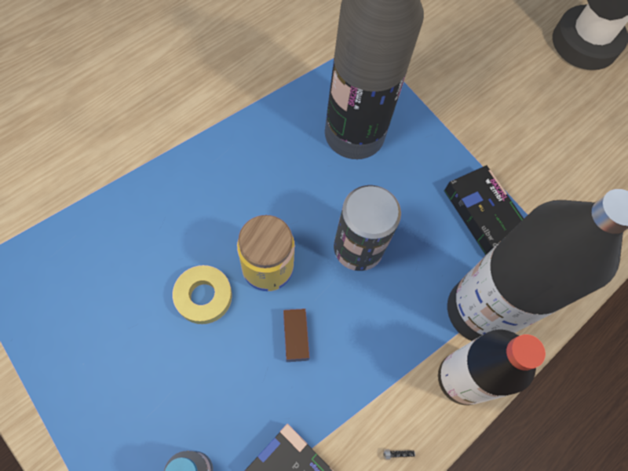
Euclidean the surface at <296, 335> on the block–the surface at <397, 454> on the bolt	6.9 inches
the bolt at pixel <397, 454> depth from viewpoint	24.1 inches
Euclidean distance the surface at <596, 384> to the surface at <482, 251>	33.2 inches
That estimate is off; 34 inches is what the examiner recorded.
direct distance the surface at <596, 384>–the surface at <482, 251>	34 inches
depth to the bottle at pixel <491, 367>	20.8 inches
